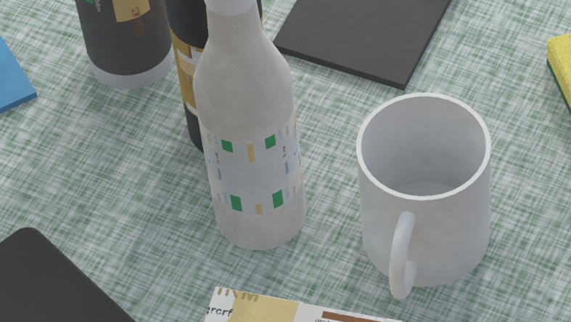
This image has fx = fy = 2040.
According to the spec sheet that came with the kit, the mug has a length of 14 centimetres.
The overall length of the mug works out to 14 centimetres.
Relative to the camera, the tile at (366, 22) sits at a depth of 161 centimetres.
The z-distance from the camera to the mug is 150 centimetres.
